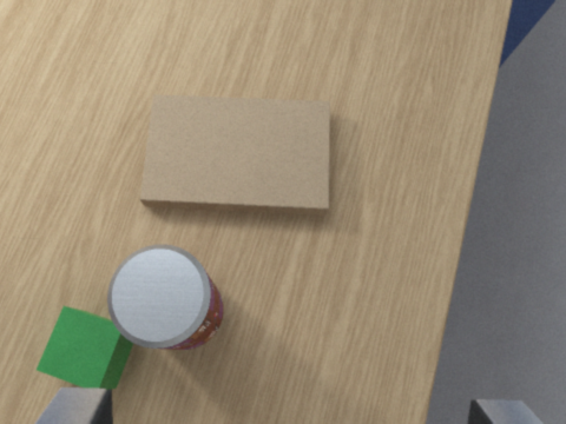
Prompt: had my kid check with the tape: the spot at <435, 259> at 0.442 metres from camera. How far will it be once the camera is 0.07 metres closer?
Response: It works out to 0.372 metres.

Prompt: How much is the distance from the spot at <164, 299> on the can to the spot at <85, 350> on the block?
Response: The direct distance between the spot at <164, 299> on the can and the spot at <85, 350> on the block works out to 0.106 metres.

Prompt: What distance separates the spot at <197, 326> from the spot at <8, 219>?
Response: The straight-line distance between the spot at <197, 326> and the spot at <8, 219> is 0.249 metres.

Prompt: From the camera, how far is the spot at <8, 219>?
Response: Measured from the camera, the spot at <8, 219> is 0.434 metres away.

